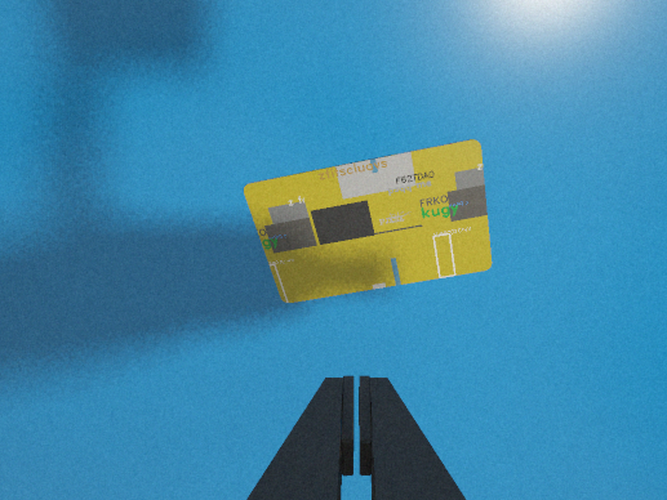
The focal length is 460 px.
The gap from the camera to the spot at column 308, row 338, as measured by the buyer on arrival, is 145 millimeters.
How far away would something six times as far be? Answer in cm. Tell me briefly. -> It works out to 87 centimetres.
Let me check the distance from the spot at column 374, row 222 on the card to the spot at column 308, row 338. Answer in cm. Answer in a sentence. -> A string stretched from the spot at column 374, row 222 on the card to the spot at column 308, row 338 would measure 4.5 centimetres.
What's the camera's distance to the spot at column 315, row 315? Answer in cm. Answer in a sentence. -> The depth of the spot at column 315, row 315 is 14 centimetres.
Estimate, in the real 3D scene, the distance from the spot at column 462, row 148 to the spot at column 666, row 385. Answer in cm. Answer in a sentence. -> The vector from the spot at column 462, row 148 to the spot at column 666, row 385 has a length of 10.9 centimetres.
